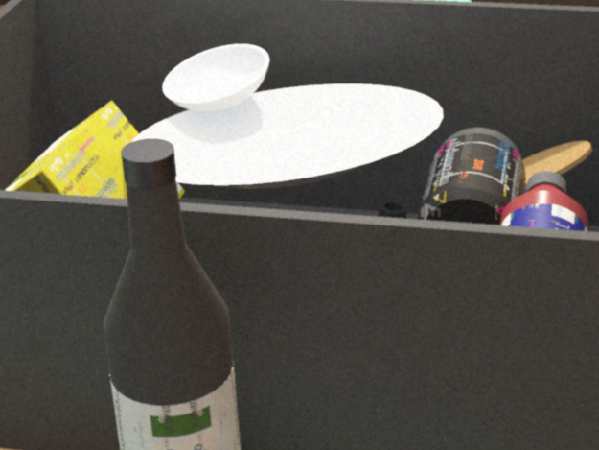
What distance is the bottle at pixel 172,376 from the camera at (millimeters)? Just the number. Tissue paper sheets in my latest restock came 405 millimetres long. 742
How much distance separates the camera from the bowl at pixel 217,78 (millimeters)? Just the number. 1134
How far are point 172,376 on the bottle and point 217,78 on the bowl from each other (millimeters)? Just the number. 449
